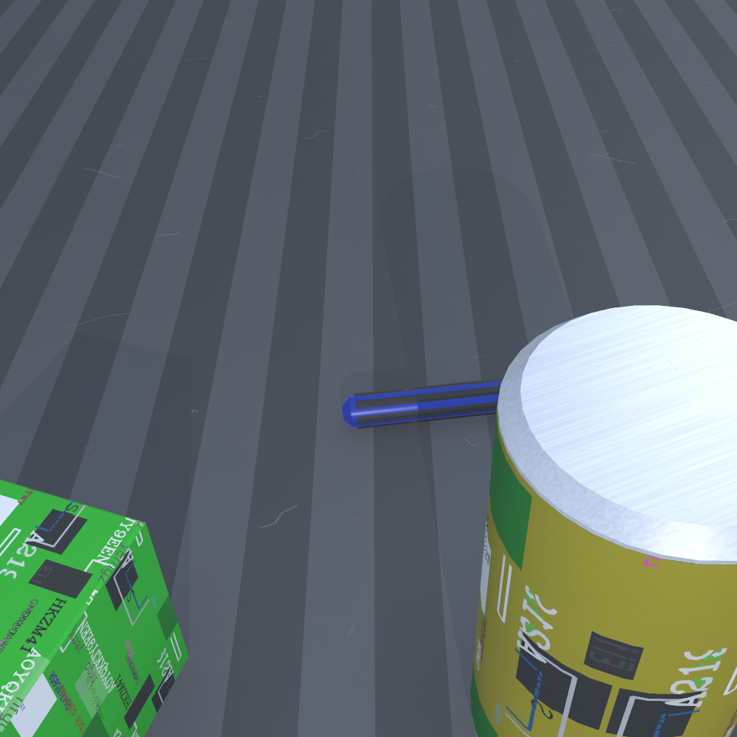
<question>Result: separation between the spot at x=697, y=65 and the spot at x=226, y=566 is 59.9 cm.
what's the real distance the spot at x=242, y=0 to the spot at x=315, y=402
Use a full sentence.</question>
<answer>A string stretched from the spot at x=242, y=0 to the spot at x=315, y=402 would measure 59.1 cm.</answer>
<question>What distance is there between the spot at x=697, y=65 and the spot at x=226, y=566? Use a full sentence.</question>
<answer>Measured point to point, the spot at x=697, y=65 and the spot at x=226, y=566 are 59.9 cm apart.</answer>
